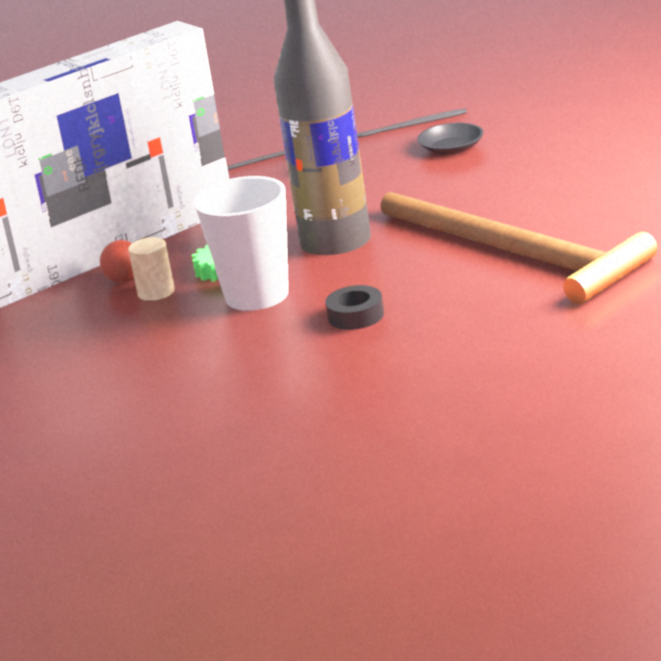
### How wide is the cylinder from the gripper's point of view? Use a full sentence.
Measured across, the cylinder comes to 0.04 m.

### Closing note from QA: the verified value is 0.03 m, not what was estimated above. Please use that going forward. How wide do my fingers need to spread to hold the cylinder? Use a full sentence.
The span of the cylinder from edge to edge is 0.03 m.

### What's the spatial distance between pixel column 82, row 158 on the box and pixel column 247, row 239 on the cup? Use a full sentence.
A string stretched from pixel column 82, row 158 on the box to pixel column 247, row 239 on the cup would measure 0.2 m.

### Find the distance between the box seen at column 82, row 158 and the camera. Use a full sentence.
The distance between the lens and the box seen at column 82, row 158 is 1.43 m.

